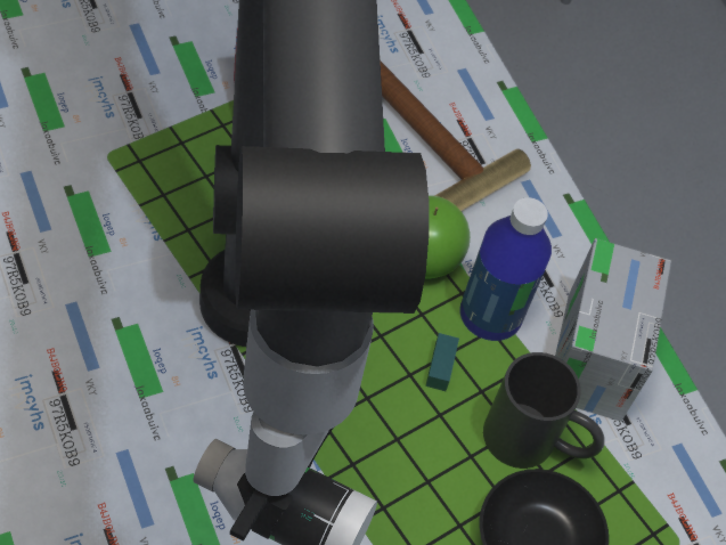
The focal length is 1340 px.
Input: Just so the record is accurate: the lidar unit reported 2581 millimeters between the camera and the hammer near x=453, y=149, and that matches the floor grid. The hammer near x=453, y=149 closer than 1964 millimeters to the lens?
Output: no
